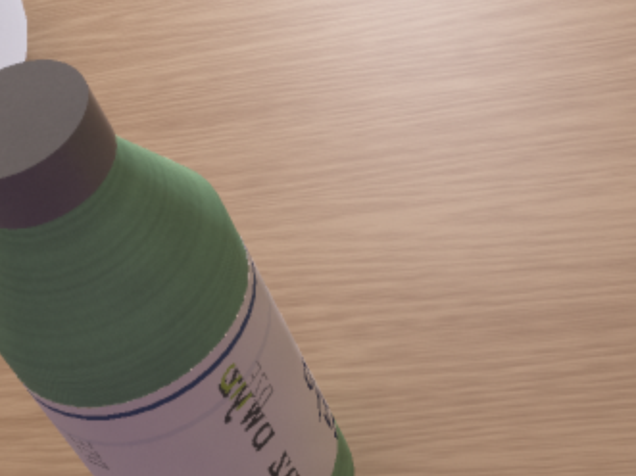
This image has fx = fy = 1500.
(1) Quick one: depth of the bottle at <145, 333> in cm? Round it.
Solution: 28 centimetres
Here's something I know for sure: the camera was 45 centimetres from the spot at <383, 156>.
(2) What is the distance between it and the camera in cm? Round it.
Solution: 45 centimetres
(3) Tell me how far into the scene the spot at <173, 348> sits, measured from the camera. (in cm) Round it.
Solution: 30 centimetres
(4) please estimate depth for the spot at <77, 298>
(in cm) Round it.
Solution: 29 centimetres
